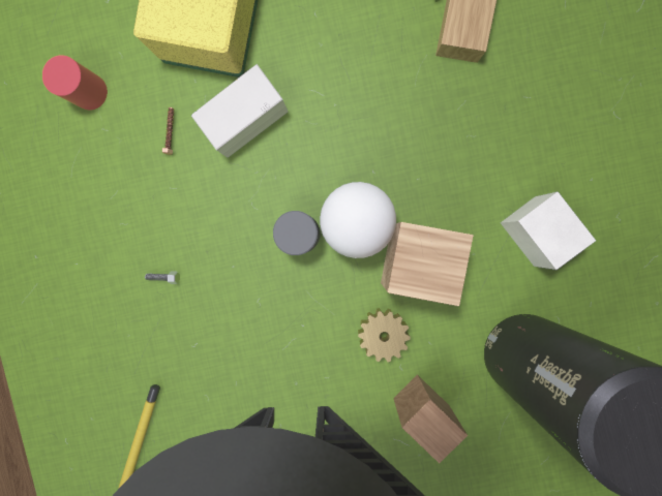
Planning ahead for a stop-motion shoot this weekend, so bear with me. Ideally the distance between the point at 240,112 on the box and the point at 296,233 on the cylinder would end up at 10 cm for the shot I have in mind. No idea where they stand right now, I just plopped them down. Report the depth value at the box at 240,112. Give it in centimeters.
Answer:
I'd say 25.9 cm.
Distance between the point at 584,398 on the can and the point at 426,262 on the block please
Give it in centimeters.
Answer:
About 10.9 cm, straight-line.
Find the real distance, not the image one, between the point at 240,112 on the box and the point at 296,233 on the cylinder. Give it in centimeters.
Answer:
Somewhere around 10.2 cm.
